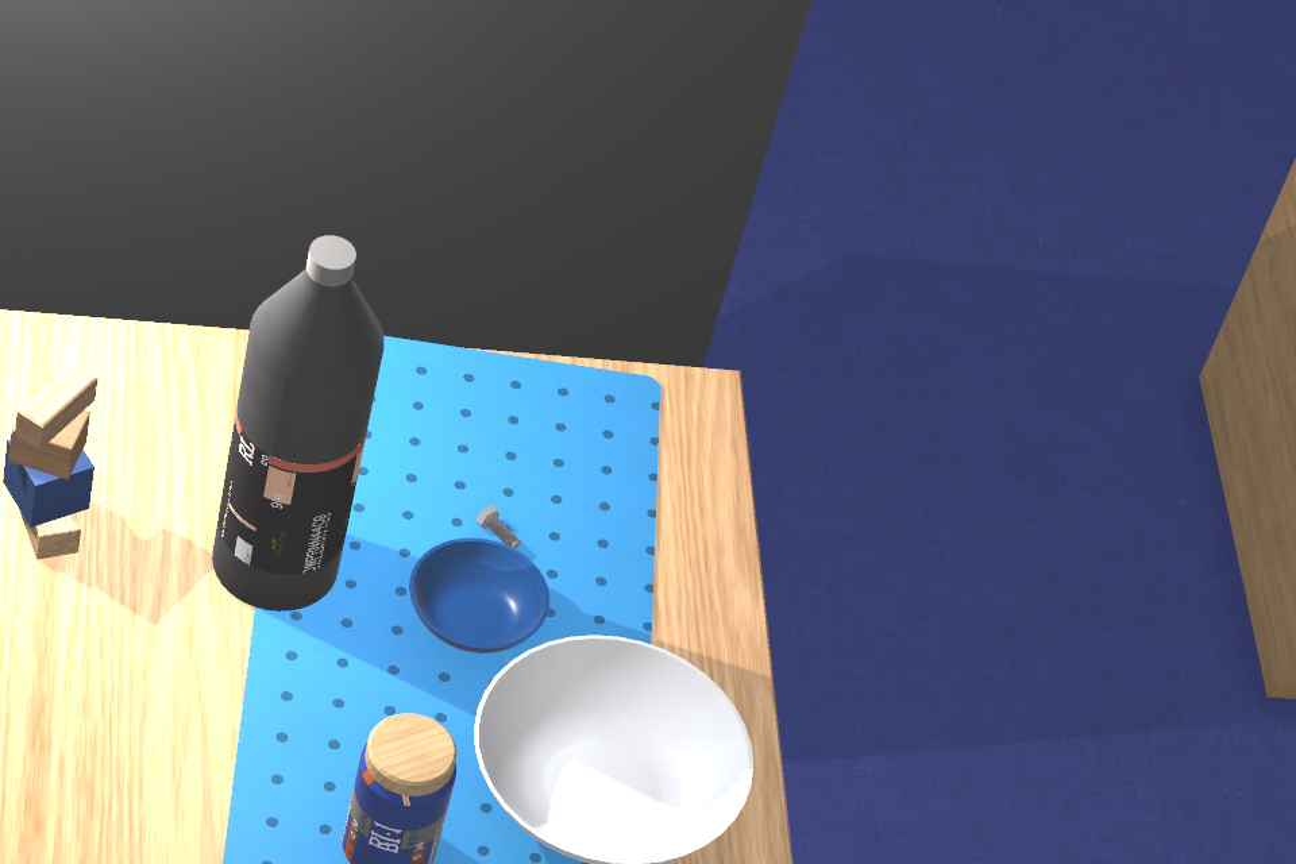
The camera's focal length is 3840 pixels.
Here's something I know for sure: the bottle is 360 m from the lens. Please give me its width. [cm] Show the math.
360 m can't be right, so I'll go by the picture.
Distance ≈ 252.6 cm
Endpoints: (235, 411), (366, 433)
Size in the image = √((366 - 235)² + (433 - 411)²) = 133 px
Physical size = distance · size in the image / focal length = 252.6 · 133 / 3840 = 8.7 cm
